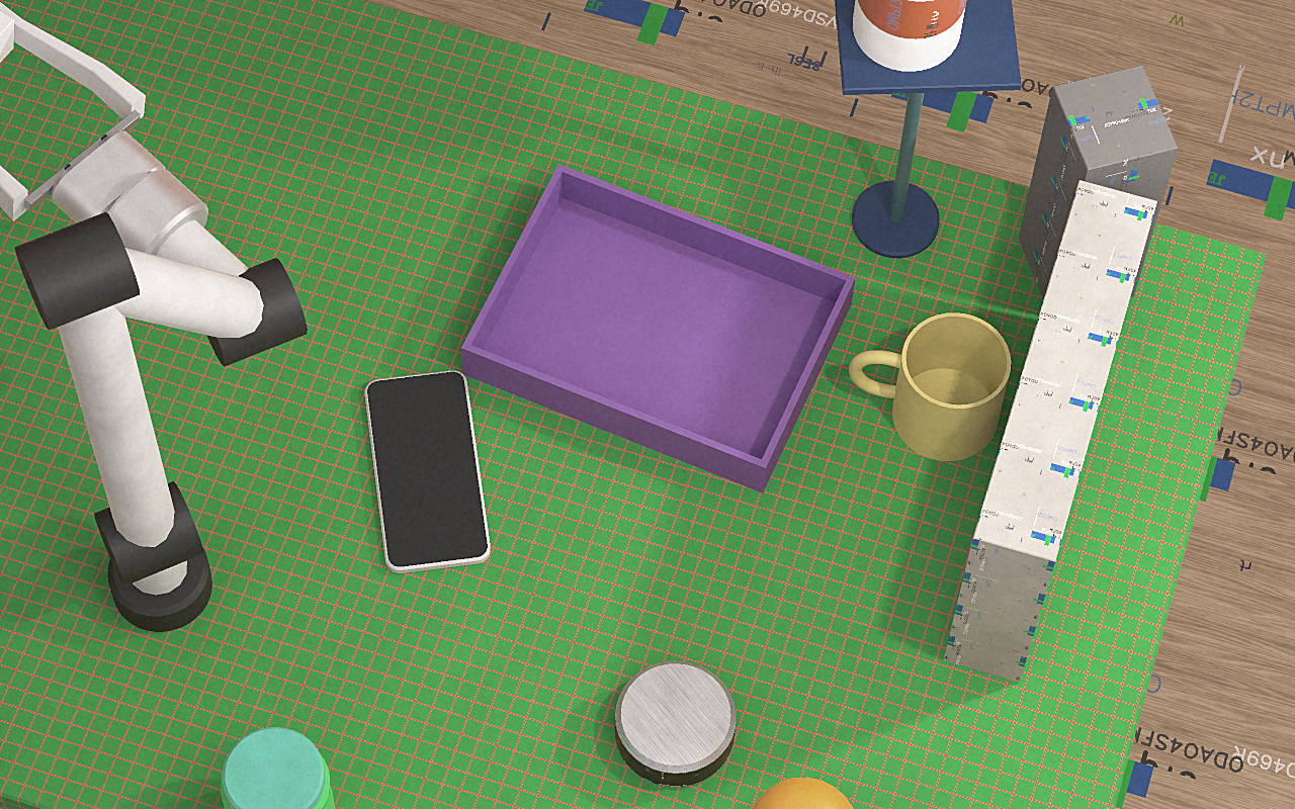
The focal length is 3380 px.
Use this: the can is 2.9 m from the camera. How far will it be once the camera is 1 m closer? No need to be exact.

1.9 m

